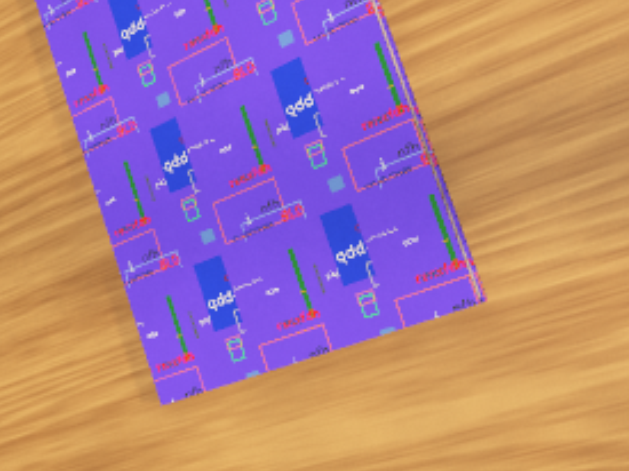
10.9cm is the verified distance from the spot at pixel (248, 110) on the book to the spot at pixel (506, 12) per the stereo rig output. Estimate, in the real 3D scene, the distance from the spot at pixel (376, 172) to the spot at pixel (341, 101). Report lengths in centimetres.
Roughly 3.2cm.
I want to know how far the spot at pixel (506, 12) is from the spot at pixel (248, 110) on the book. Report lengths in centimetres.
10.9cm.
